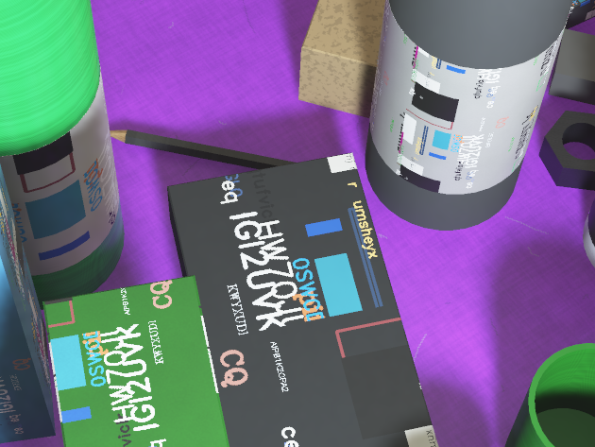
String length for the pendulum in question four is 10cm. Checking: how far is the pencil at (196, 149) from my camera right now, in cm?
~83.9cm.

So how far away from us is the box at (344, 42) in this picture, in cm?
~82.4cm.

